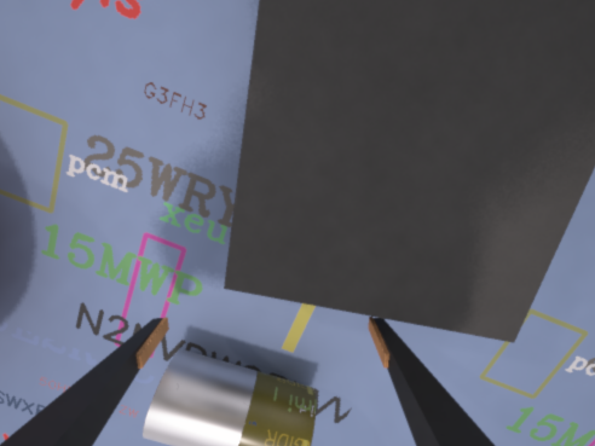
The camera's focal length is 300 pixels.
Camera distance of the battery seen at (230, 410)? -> The scene depth at the battery seen at (230, 410) is 112 mm.
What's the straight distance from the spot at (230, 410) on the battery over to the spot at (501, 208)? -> Measured point to point, the spot at (230, 410) on the battery and the spot at (501, 208) are 113 mm apart.
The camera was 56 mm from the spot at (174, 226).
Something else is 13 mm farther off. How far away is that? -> That comes to 69 mm.
